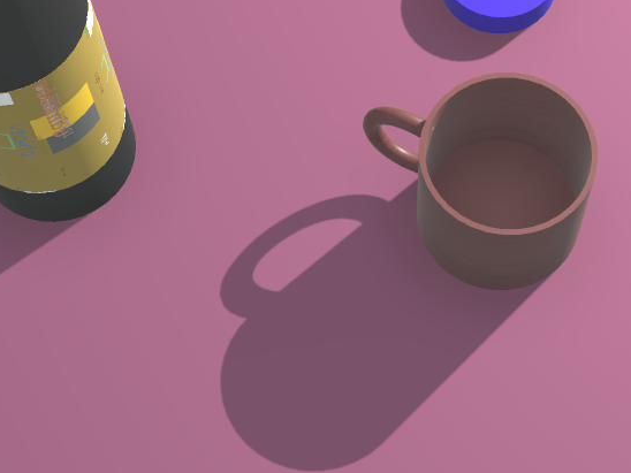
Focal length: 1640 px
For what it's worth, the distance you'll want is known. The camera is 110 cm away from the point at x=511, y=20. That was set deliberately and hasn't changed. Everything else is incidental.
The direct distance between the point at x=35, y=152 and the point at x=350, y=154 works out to 21.7 cm.
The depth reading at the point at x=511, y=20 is 110 cm.
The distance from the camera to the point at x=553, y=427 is 101.1 cm.
